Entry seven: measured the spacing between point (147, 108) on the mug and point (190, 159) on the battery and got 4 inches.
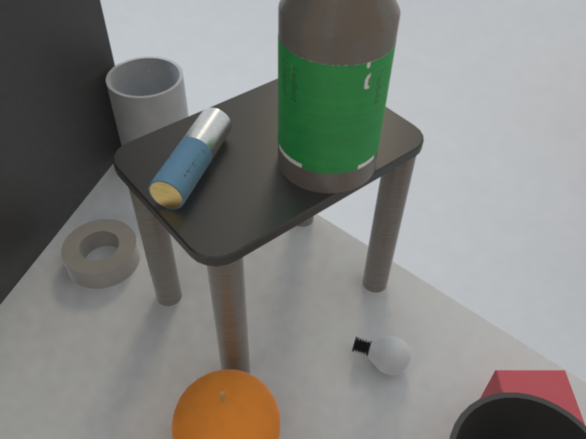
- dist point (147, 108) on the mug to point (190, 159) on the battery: 4 inches
